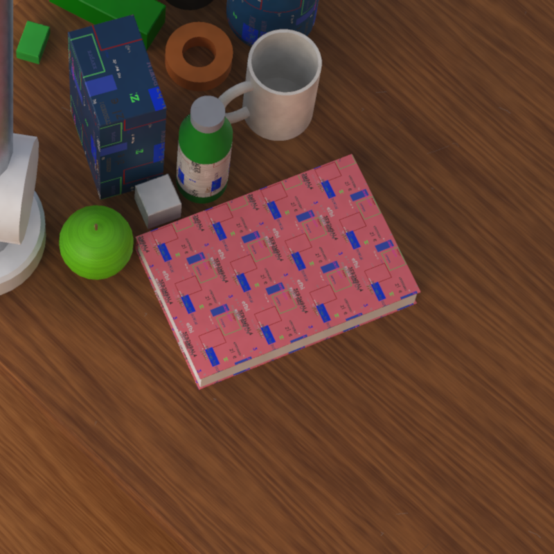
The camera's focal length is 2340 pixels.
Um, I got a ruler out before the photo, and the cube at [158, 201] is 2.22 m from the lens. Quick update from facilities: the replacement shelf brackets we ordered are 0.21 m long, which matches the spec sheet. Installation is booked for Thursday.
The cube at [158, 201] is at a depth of 2.22 m.
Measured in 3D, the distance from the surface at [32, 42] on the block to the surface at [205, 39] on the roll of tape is 0.17 m.
